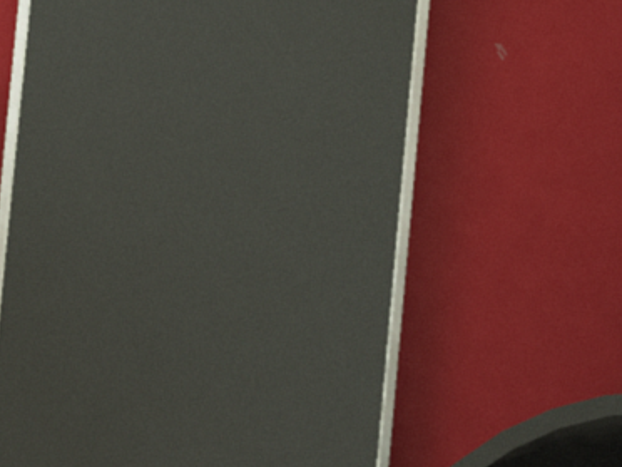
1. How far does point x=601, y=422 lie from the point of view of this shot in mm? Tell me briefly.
Somewhere near 586 mm.
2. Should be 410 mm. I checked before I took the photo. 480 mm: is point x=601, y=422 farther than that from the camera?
no
